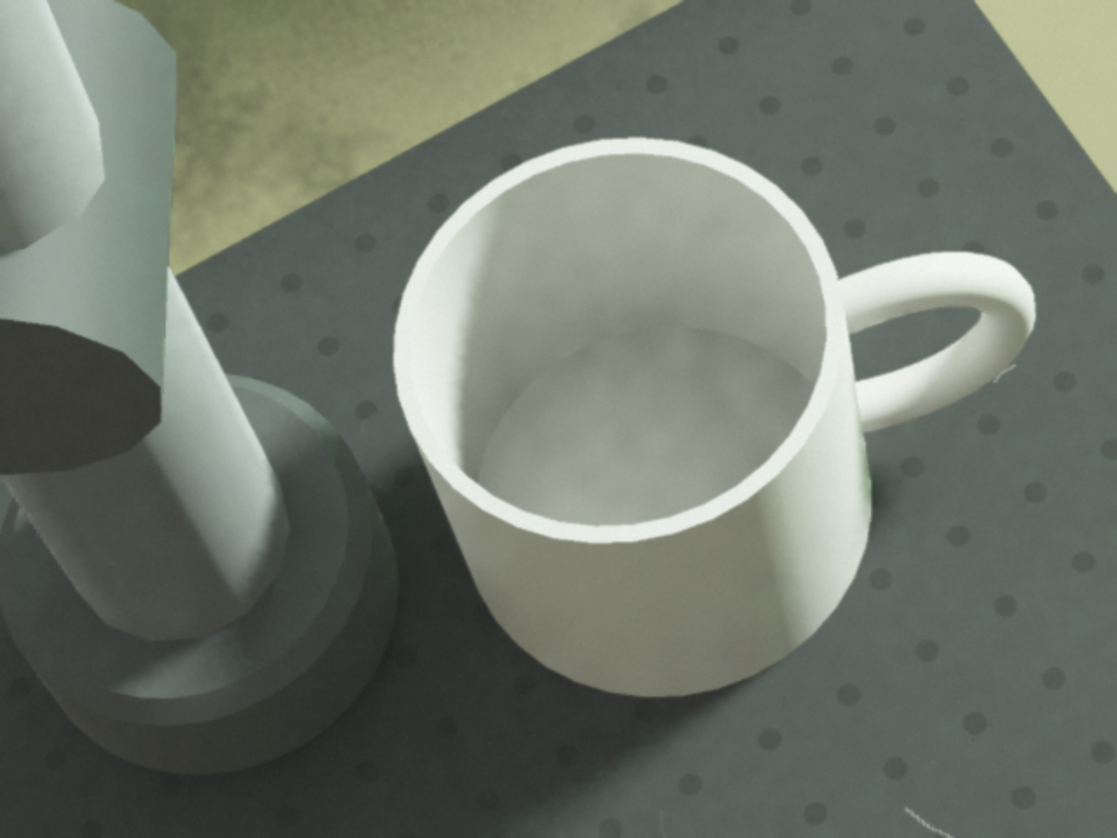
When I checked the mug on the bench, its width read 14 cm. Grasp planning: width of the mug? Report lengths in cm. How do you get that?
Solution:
Real span: about 14.0 cm (your figure)
No estimate is needed, so the answer is 14.0 cm.
